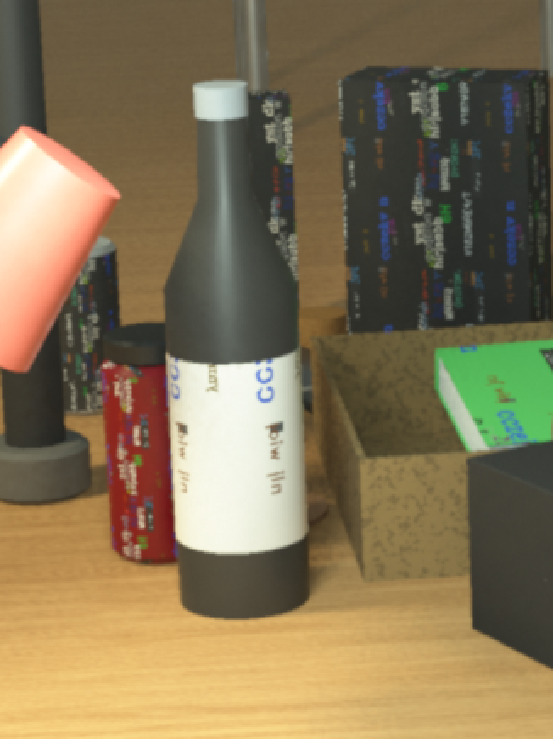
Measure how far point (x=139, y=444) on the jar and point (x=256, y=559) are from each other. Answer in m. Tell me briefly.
~0.13 m

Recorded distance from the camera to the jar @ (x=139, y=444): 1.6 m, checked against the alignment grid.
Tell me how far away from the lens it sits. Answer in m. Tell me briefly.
1.6 m.

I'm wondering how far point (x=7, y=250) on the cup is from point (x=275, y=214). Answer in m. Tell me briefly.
0.82 m

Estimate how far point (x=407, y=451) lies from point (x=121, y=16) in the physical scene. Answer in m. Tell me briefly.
2.31 m

